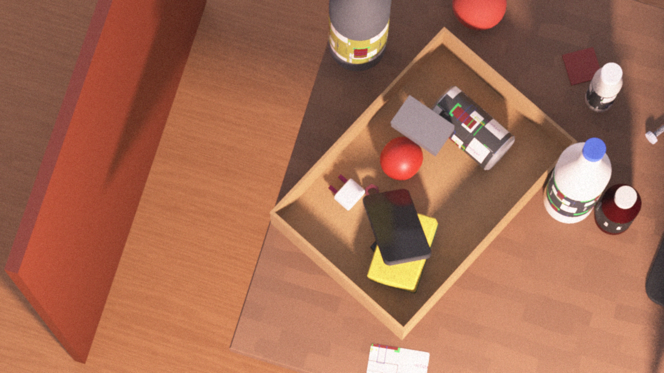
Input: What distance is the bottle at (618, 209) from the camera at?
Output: 3 m.
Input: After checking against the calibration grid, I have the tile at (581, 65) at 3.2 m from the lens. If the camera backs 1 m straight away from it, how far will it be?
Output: 4.2 m.
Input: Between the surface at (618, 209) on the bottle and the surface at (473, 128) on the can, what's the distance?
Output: 0.25 m.
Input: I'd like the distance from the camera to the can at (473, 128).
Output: 3.11 m.
